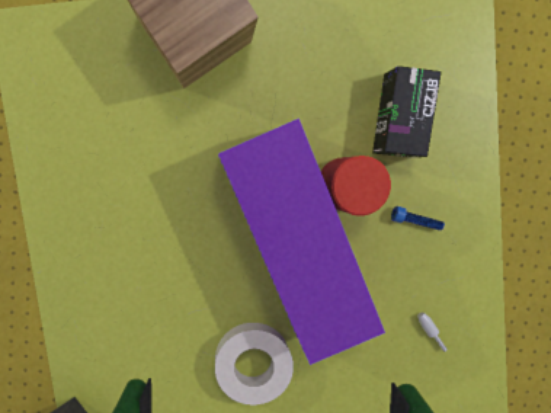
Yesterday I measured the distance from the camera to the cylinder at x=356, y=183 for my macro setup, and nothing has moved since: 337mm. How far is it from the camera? 337mm.
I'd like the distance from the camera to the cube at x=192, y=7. Approximately 305mm.
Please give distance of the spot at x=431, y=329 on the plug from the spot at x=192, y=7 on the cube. Approximately 300mm.
